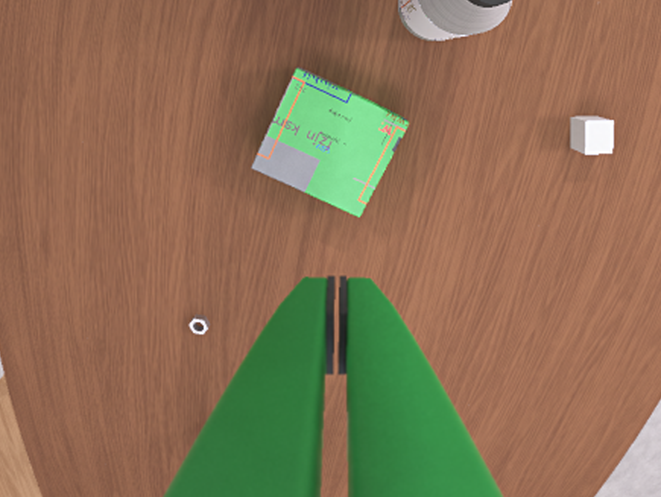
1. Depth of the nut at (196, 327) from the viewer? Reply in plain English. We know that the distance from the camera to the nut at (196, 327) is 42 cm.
The camera is 42 cm from the nut at (196, 327).
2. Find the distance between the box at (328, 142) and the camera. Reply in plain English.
That's 32.2 cm.
